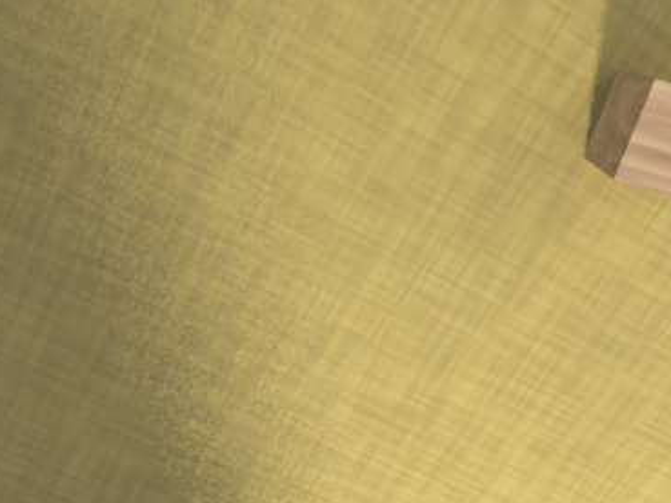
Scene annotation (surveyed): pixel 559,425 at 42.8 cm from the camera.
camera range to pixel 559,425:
42.8 cm
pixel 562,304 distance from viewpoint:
39.9 cm
